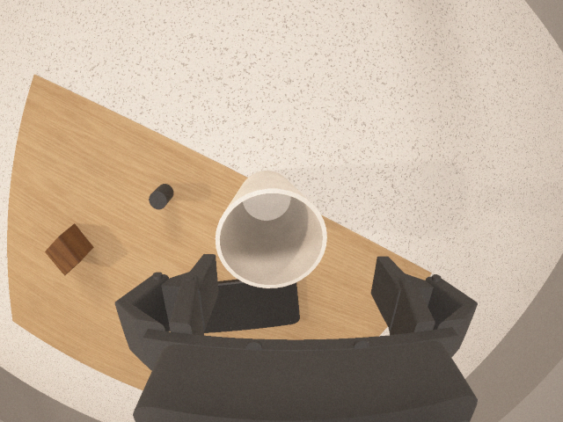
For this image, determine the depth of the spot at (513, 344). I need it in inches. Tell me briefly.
64.6 inches or so.
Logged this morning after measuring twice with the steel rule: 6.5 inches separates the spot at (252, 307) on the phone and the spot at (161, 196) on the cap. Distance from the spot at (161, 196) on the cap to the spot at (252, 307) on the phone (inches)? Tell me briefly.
You said it's 6.5 inches.
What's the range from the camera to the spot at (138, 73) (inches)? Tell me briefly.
The camera is 9 inches from the spot at (138, 73).
